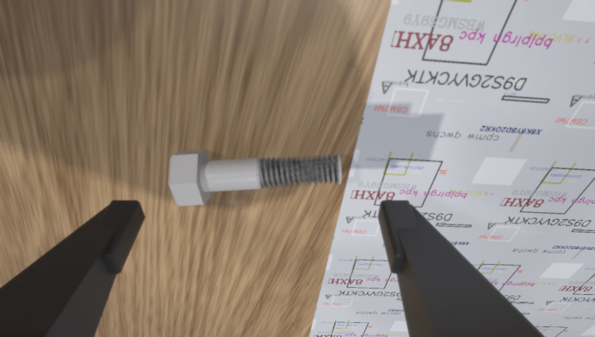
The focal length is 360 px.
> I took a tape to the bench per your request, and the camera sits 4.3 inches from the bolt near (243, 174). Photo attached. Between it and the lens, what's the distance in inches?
4.3 inches from the camera.
